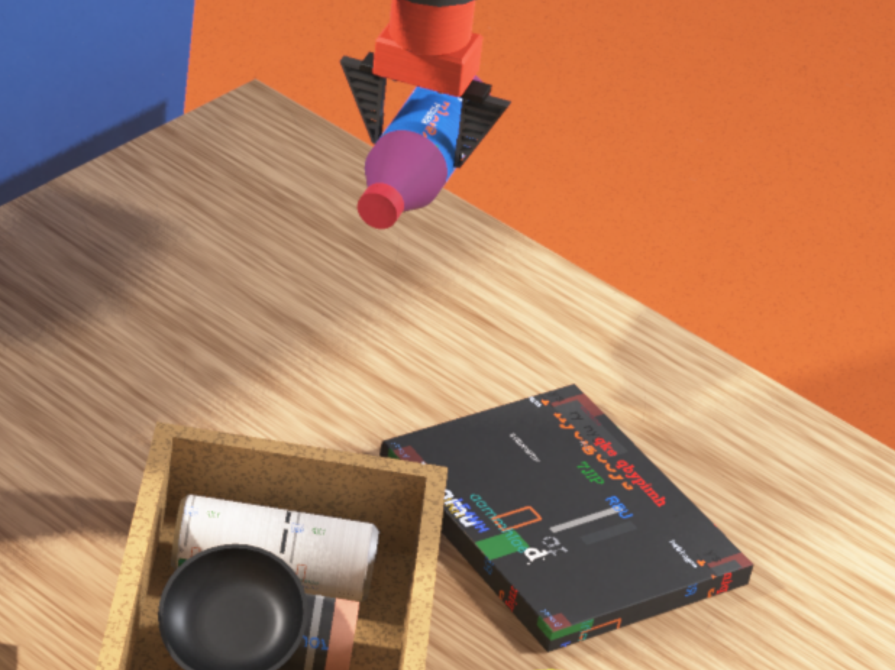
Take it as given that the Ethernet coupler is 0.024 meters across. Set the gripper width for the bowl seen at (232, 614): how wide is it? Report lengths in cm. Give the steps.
Distance from the camera ≈ 178.0 cm
Opposite edges: (182, 664), (284, 562)
Size in pixels = √((284 - 182)² + (664 - 562)²) = 144 px
Focal length ≈ 2780 px
Real size = distance from the camera × size in pixels / focal length = 178.0 × 144 / 2780 = 9.2 cm
